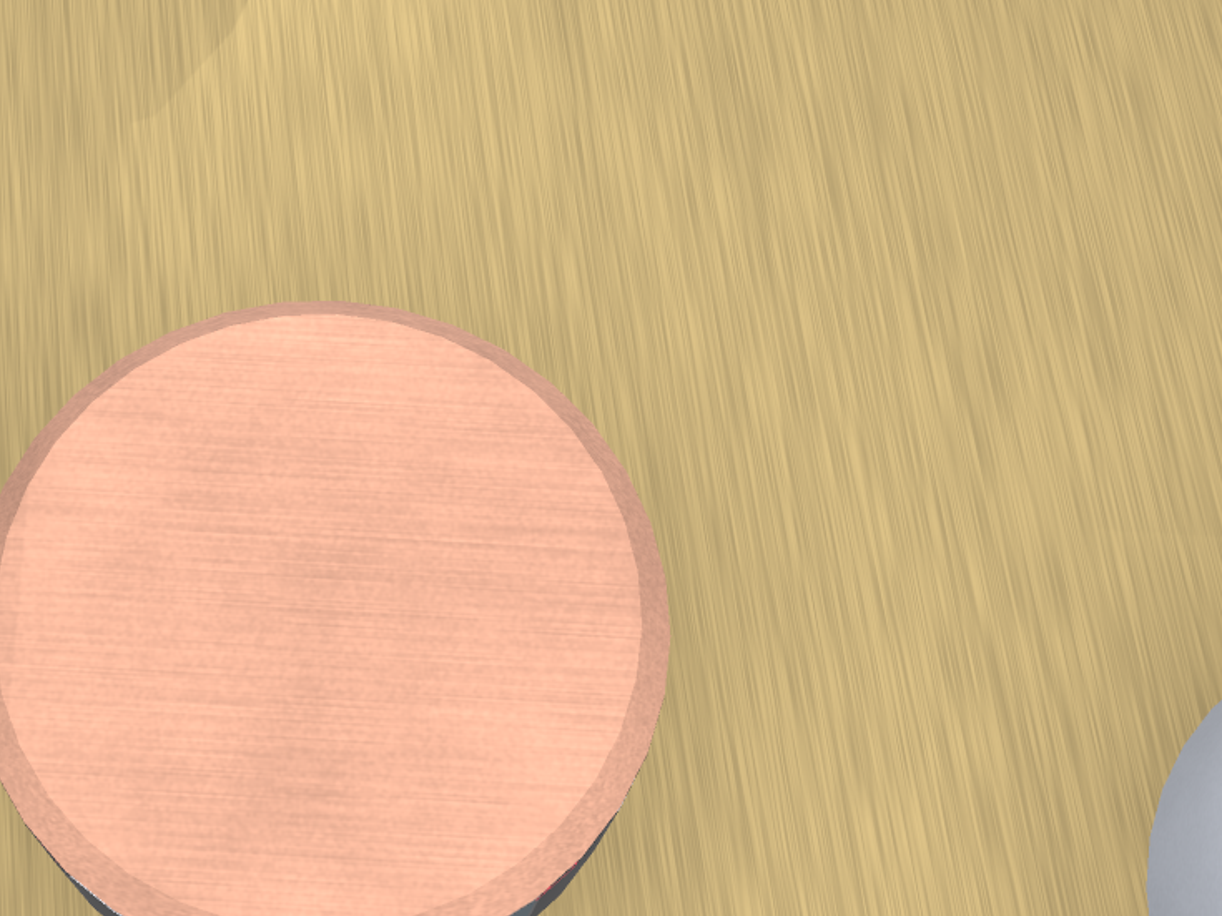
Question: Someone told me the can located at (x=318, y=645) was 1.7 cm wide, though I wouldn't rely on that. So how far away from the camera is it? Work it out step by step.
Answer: Real size ≈ 8.4 cm
Endpoints: (74, 887), (565, 397)
Apparent size = sqrt((565 - 74)^2 + (887 - 397)^2) = 694 px
Focal length ≈ 1920 px
Distance = focal length * real size / apparent size = 1920 * 8.4 / 694 = 23.2 cm
